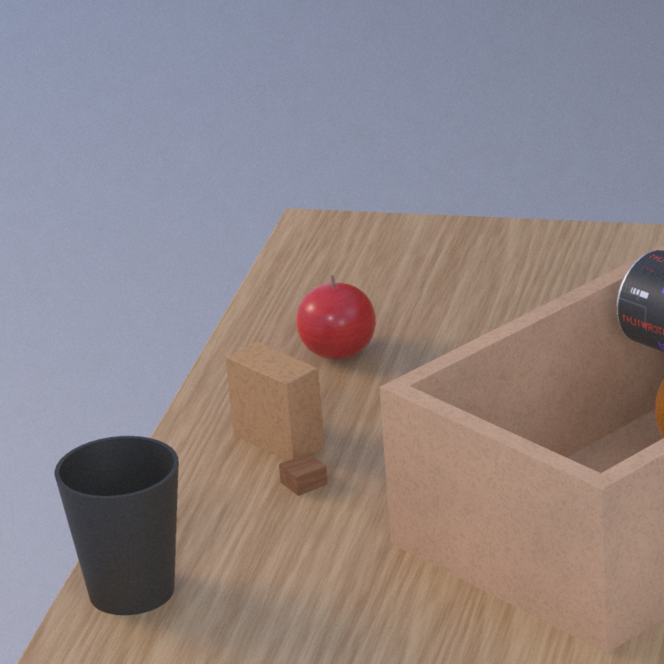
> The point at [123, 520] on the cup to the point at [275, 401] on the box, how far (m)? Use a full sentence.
The 3D distance between the point at [123, 520] on the cup and the point at [275, 401] on the box comes to 0.2 metres.
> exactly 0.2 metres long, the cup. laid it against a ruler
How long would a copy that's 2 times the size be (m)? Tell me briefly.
That comes to 0.4 metres.
